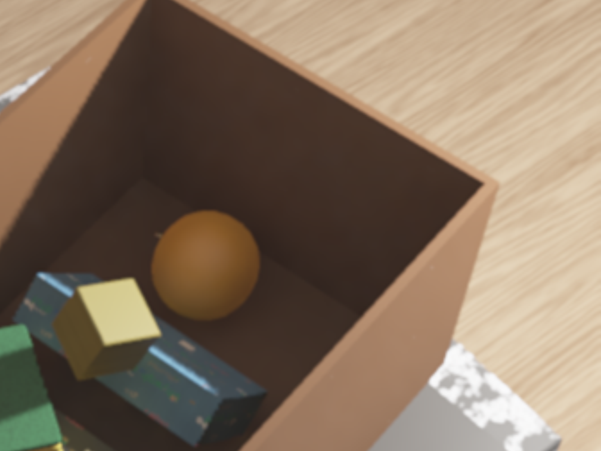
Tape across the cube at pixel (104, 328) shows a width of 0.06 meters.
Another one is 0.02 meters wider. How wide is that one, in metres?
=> That would be 0.08 meters.
